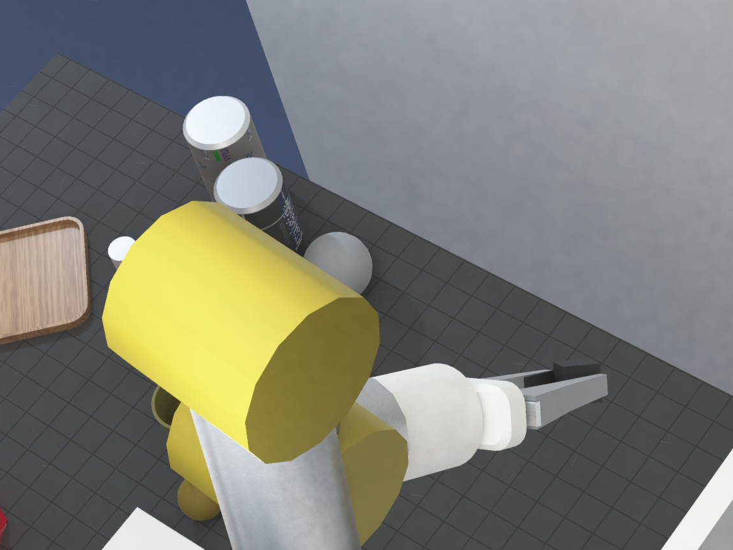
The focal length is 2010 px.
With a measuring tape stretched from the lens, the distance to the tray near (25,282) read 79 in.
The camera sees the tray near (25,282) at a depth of 79 in.
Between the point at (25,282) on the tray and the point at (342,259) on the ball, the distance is 13.6 in.
